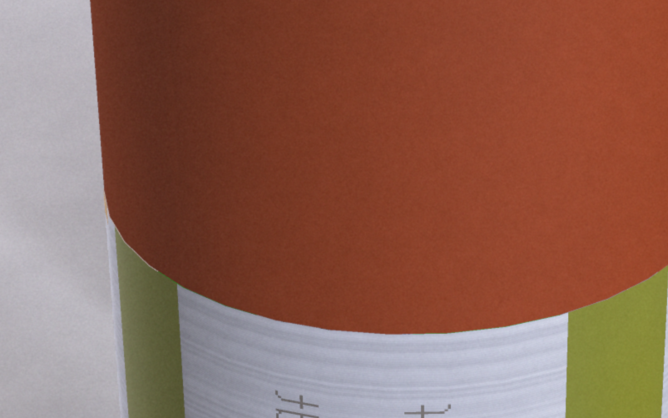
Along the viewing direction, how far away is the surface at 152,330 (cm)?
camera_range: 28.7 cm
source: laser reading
That's 28.7 cm.
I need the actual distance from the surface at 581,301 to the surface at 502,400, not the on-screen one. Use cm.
It comes to 1.3 cm.
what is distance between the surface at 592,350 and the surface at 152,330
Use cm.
I get 4.8 cm.
